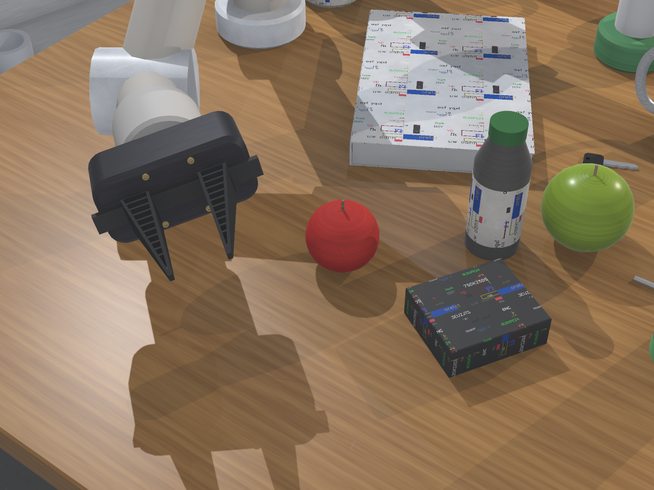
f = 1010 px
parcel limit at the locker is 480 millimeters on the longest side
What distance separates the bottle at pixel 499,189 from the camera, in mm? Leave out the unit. 800
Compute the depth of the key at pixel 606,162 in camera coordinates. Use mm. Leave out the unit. 948
